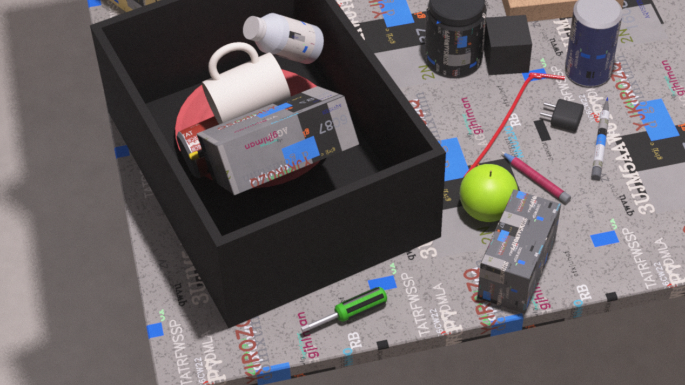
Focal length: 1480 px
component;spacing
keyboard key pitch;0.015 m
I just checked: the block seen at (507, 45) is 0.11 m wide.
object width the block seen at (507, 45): 0.11 m
